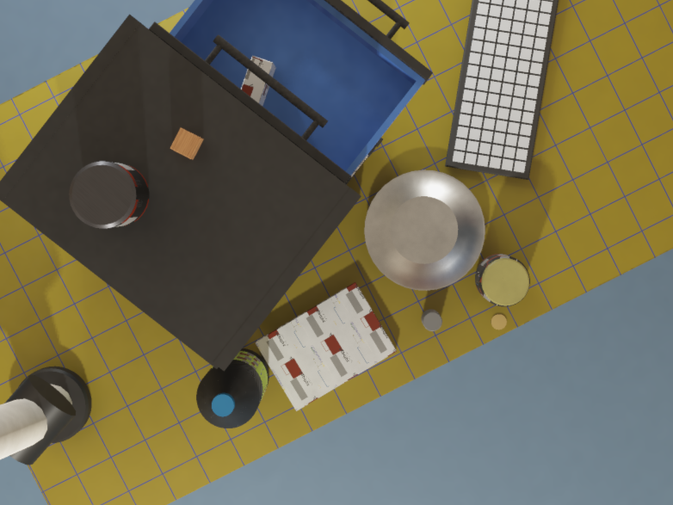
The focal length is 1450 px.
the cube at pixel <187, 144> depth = 1.67 m
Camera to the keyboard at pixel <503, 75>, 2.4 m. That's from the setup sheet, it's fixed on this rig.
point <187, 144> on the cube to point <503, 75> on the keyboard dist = 0.76 m
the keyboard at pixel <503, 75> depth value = 2.4 m
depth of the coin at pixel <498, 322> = 2.43 m
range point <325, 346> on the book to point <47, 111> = 0.61 m
